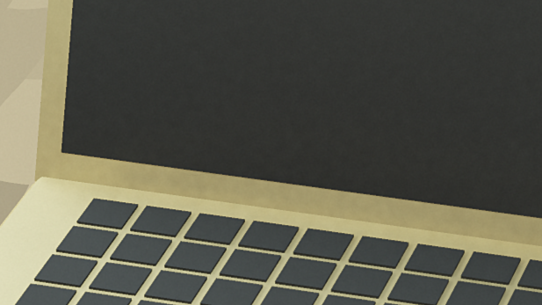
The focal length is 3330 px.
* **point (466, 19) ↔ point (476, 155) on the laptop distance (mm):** 45
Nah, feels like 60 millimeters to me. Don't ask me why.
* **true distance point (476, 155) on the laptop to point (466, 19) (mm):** 45
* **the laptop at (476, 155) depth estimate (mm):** 1093
